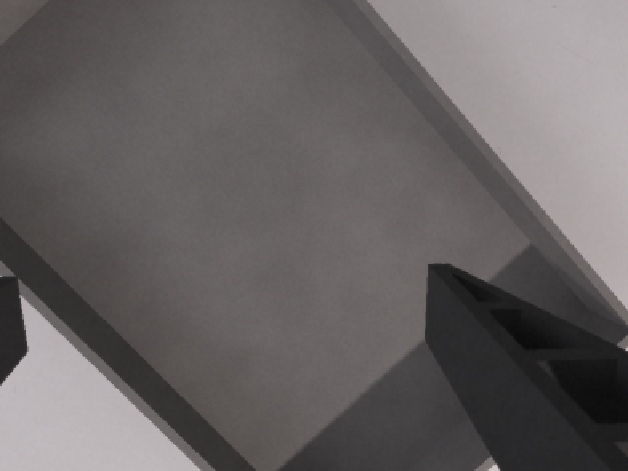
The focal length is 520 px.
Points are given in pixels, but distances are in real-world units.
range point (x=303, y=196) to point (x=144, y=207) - 5.5 cm
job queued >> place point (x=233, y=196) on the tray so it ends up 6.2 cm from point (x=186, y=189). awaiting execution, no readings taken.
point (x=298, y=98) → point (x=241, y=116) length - 2.1 cm
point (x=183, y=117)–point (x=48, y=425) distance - 12.1 cm
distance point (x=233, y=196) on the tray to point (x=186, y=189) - 1.6 cm
